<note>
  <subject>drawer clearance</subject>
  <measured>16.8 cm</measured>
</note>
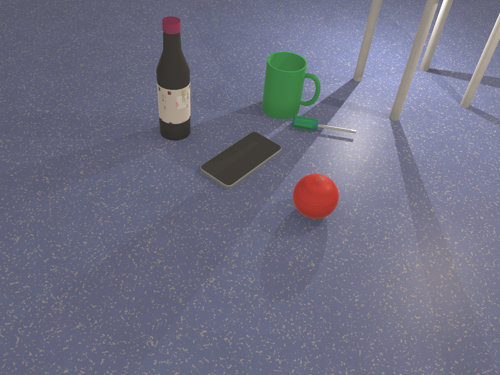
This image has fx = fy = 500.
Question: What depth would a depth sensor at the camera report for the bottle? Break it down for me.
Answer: True size ≈ 23.4 cm
Endpoints: (171, 16), (174, 140)
Size in pixels = √((174 - 171)² + (140 - 16)²) = 124 px
Depth = focal length · true size / size in pixels = 500 · 23.4 / 124 = 94.4 cm
